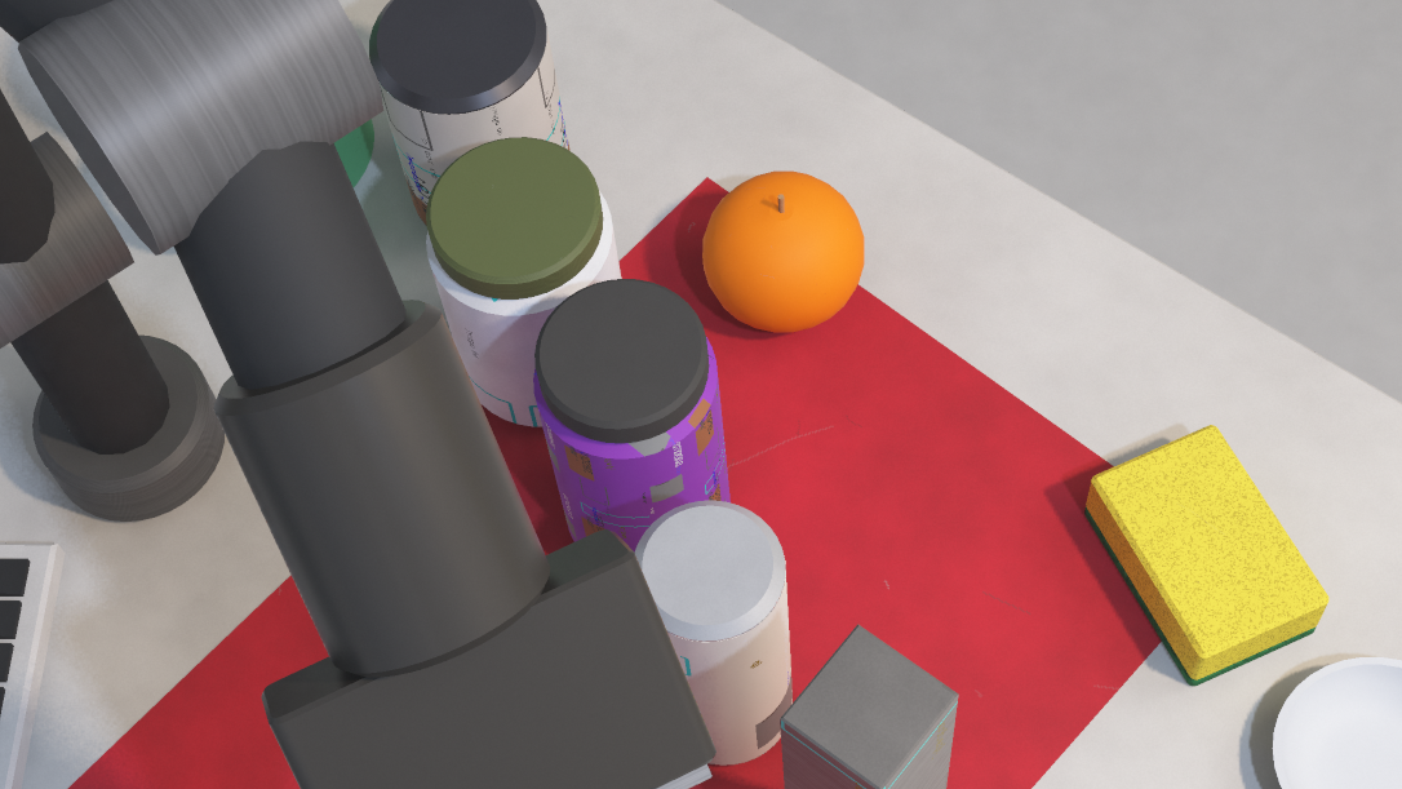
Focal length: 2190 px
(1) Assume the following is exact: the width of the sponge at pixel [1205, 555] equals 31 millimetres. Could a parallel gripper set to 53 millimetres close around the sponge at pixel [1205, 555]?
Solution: Yes.
